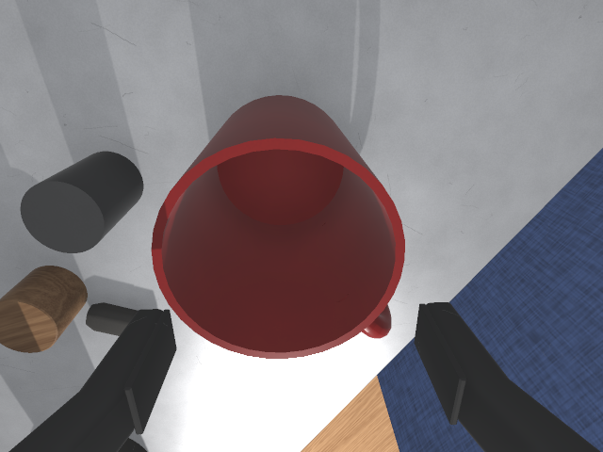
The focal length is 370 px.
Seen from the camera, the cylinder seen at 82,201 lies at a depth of 16cm.
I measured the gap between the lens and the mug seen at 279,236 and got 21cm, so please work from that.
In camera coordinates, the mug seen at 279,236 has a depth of 21cm.
